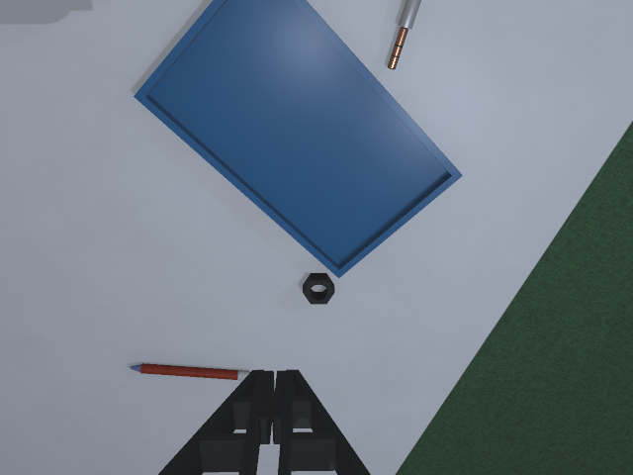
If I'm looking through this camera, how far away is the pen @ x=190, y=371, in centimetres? 49.4
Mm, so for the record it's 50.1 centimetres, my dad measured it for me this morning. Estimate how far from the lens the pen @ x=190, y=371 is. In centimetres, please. 50.1
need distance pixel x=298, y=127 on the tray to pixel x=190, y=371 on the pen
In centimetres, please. 27.5
